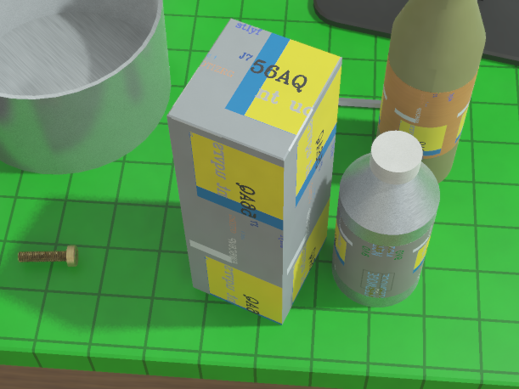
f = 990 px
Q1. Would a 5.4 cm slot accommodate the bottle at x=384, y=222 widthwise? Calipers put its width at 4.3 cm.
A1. yes

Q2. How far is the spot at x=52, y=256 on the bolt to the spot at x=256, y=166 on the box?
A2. approximately 16.6 cm

